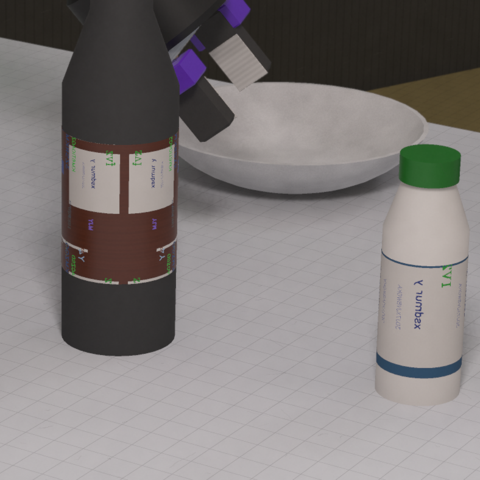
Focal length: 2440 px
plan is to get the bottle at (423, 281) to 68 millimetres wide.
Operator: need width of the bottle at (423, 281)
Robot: Around 43 millimetres, I'd say.
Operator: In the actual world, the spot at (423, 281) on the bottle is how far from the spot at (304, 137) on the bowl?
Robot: 420 millimetres or so.
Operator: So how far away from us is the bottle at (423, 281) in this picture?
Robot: Roughly 1198 millimetres from the viewpoint.
